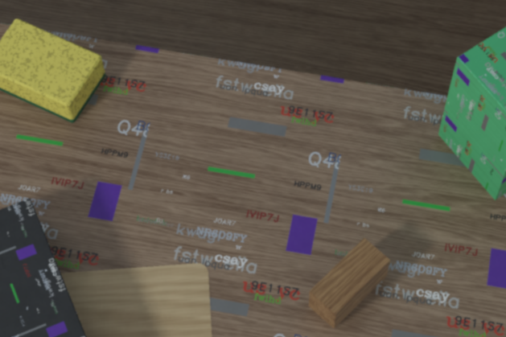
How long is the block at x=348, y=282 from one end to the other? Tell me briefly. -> I'd say 8.7 cm.
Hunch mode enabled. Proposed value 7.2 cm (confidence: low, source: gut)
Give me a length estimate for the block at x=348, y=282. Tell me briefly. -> around 8.7 cm
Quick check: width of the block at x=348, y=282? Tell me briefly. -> Maybe 4.2 cm.
